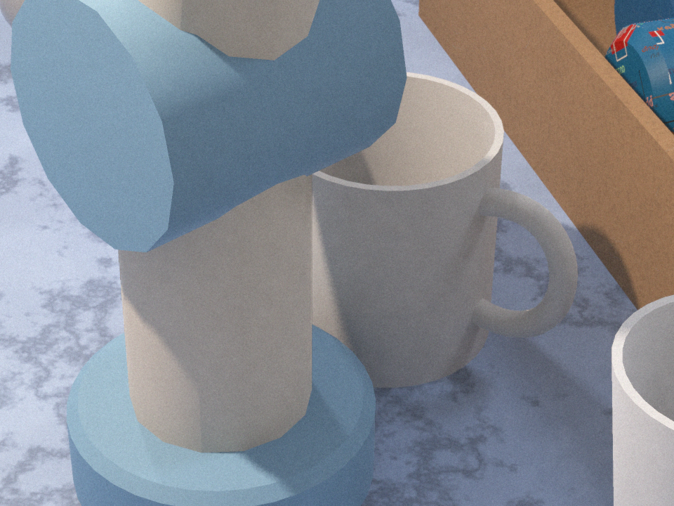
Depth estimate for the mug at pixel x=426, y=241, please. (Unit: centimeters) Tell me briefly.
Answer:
Its depth is about 59.2 cm.
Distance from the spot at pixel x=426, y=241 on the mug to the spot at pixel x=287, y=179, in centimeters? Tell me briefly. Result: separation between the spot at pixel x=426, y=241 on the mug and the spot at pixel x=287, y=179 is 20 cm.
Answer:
It comes to 20 cm.
